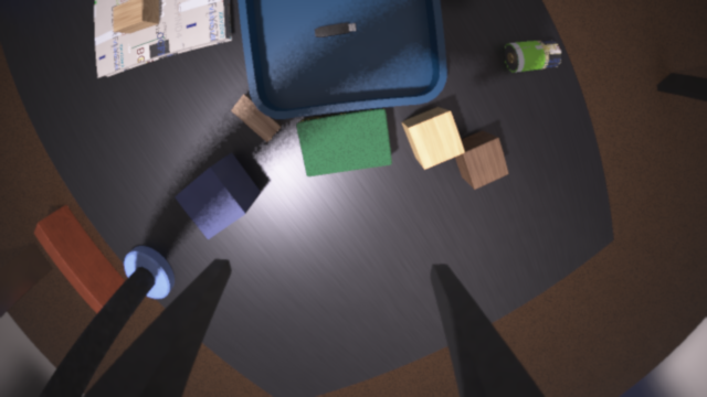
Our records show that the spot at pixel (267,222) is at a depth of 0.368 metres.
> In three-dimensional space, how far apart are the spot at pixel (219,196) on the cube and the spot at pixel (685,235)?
2.775 metres
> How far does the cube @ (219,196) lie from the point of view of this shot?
0.29 metres
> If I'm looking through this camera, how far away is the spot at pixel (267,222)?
0.368 metres
